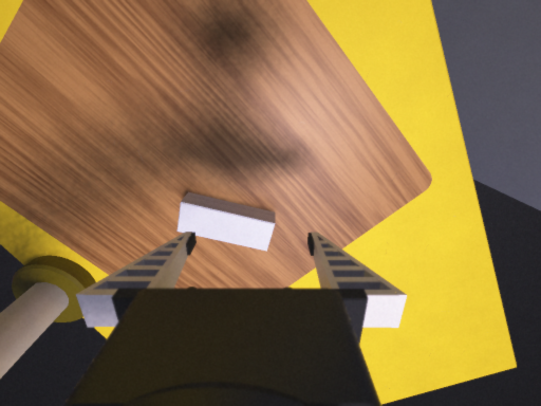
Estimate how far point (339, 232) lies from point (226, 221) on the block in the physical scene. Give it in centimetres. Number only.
12.6

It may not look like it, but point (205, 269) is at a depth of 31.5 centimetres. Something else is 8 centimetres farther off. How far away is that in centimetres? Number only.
39.5

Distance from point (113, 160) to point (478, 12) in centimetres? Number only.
69

